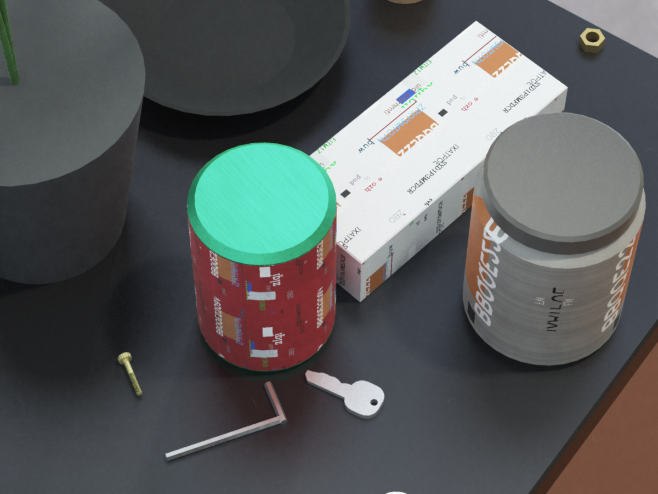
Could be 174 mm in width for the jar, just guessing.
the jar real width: 84 mm
